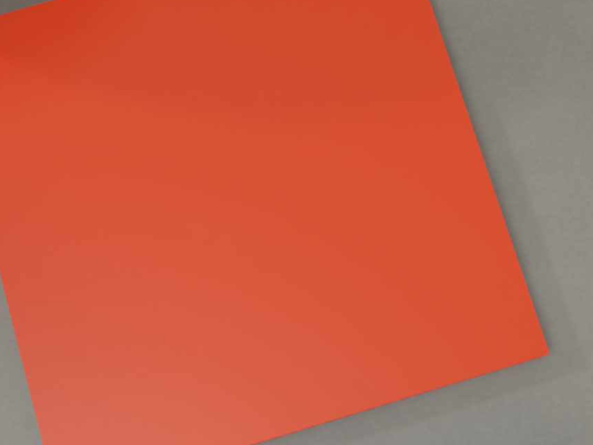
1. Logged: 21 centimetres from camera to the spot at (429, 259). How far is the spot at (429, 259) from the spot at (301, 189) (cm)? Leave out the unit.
3
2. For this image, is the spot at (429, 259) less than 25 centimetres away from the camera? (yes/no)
Yes
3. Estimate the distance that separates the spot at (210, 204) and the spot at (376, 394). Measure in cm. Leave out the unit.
4
